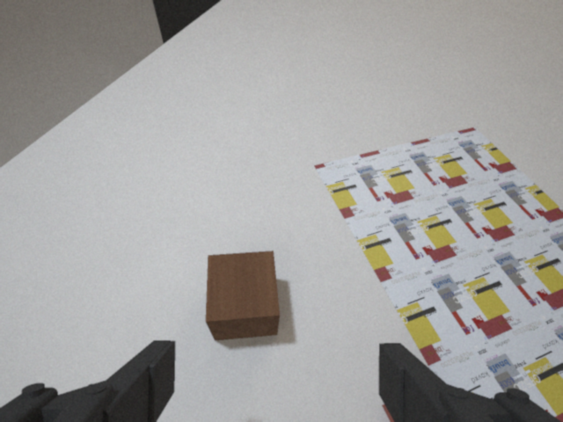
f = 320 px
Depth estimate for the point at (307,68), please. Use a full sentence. The scene depth at the point at (307,68) is 17.4 inches.
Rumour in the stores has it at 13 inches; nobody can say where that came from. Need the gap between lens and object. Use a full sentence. The camera is separated from the point at (307,68) by 17.4 inches.
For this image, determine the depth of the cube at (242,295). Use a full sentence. The cube at (242,295) has a depth from the camera of 7.9 inches.
